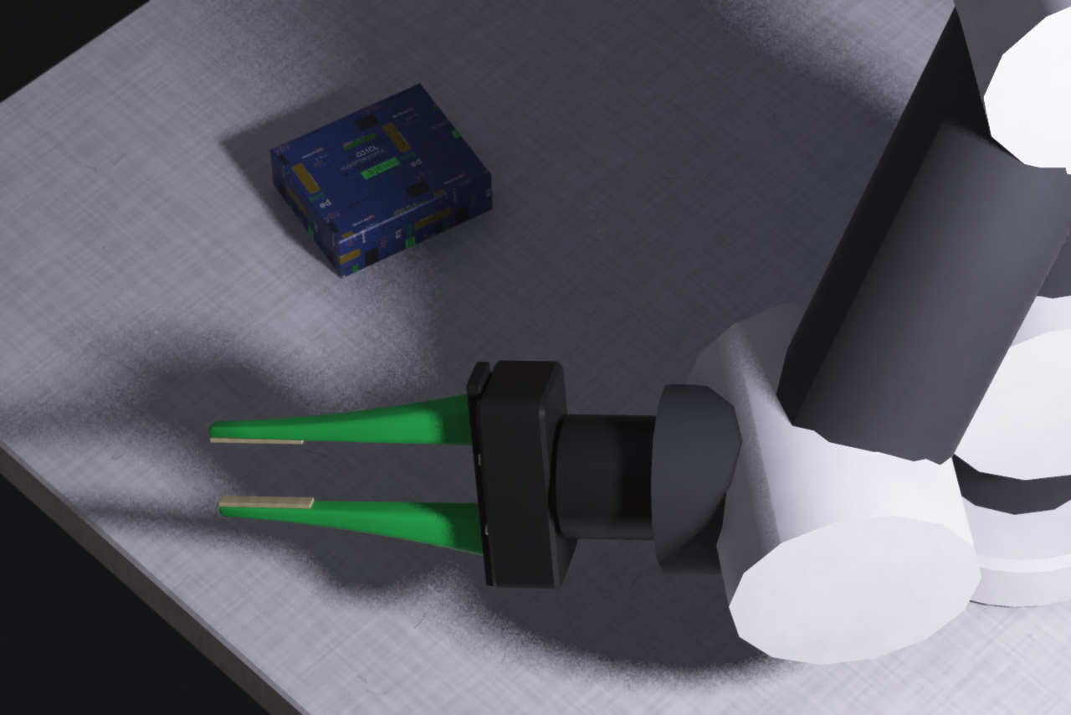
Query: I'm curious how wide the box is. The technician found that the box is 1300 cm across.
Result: Roughly 9 cm. The 1300 cm figure must have the wrong number or unit.
